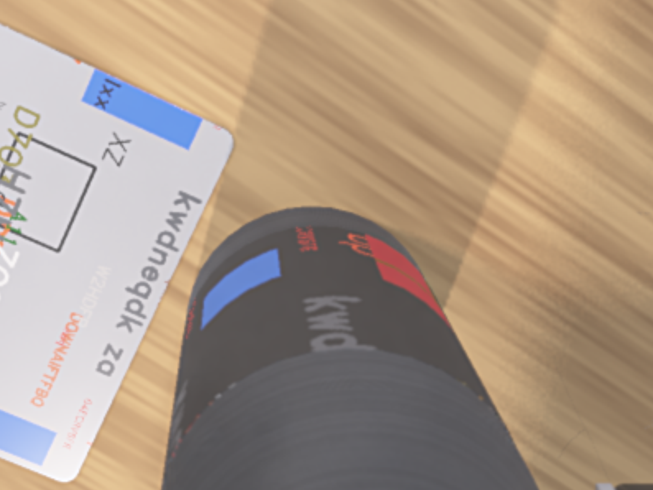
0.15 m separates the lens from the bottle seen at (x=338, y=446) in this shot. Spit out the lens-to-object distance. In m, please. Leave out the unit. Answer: 0.15
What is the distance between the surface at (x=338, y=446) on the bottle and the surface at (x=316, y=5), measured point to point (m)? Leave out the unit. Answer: 0.13
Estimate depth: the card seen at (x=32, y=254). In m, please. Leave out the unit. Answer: 0.26
